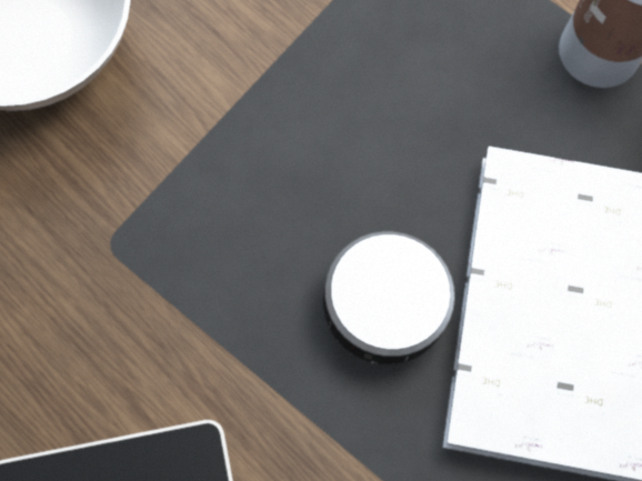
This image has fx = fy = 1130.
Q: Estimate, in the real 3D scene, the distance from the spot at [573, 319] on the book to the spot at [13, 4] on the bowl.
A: Roughly 46.4 centimeters.
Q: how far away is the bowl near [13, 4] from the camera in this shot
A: Roughly 84.2 centimeters.
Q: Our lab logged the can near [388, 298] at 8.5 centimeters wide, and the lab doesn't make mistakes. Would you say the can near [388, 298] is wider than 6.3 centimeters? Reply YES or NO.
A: YES.
